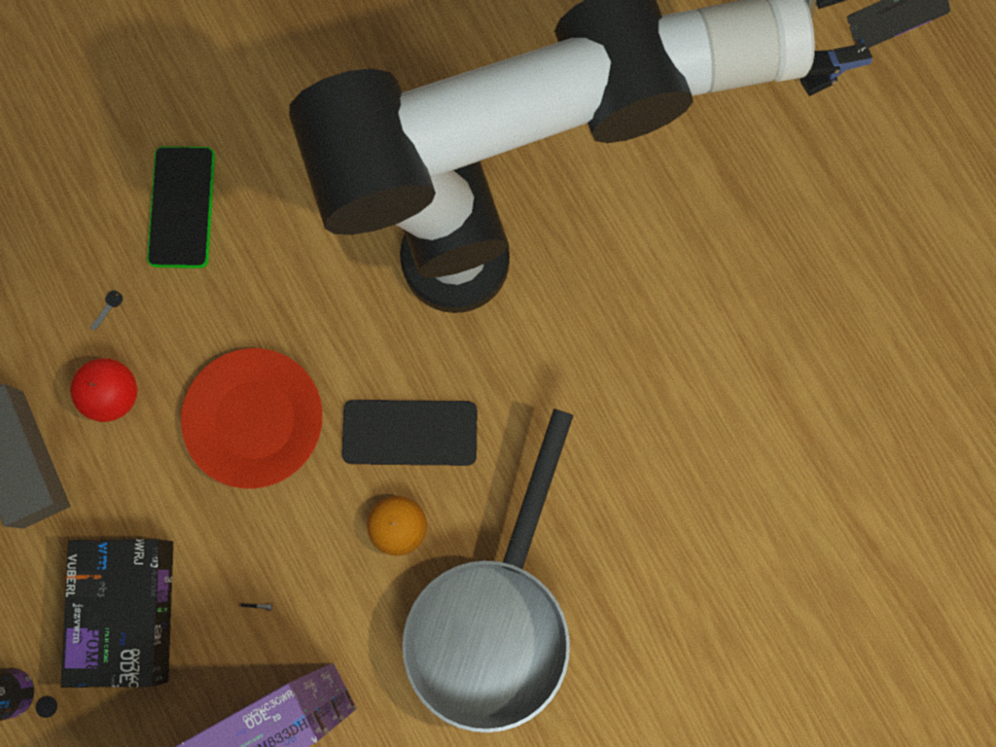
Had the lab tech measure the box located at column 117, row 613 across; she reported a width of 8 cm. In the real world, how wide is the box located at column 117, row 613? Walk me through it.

Real span ≈ 8.0 cm (as stated)
Answer: 8.0 cm
